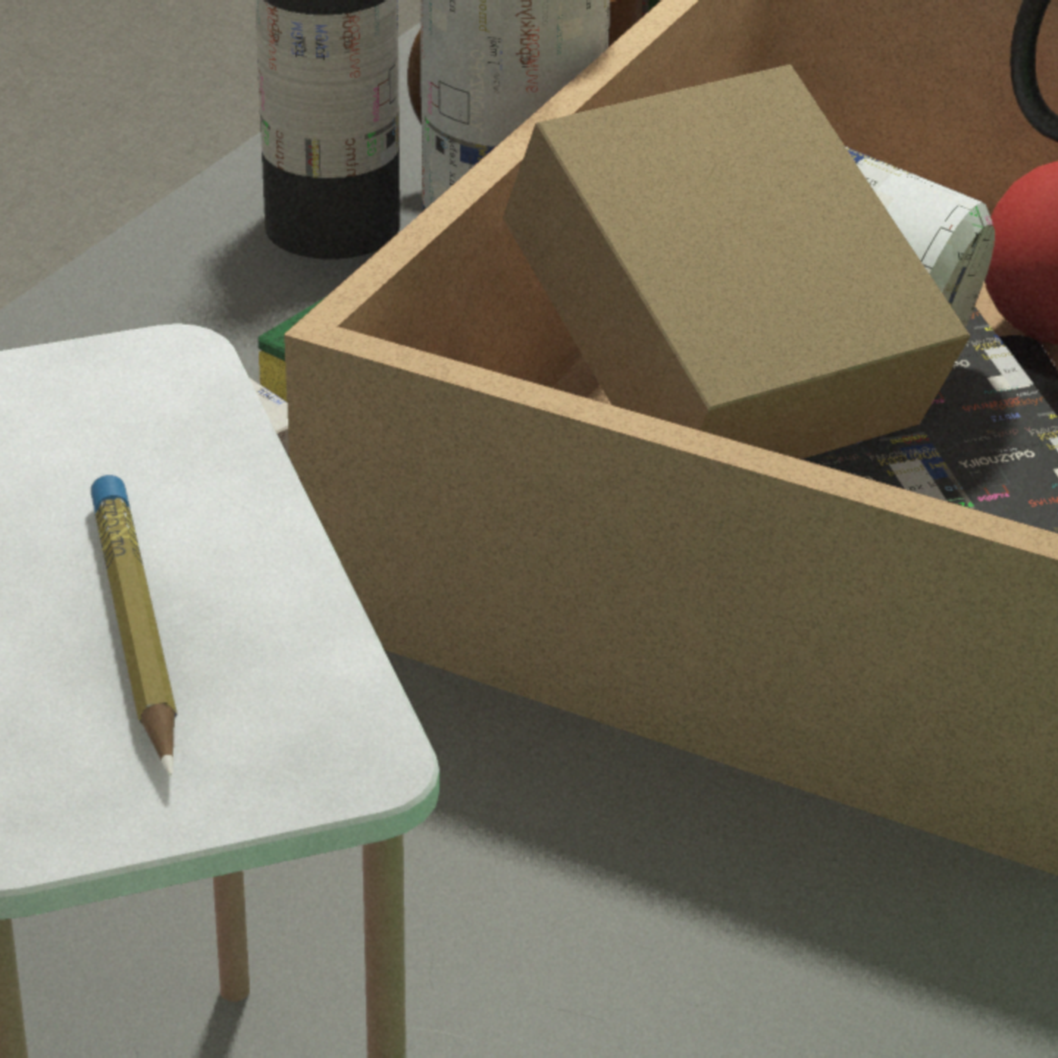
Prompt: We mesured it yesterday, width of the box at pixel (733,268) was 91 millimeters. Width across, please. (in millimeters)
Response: 91

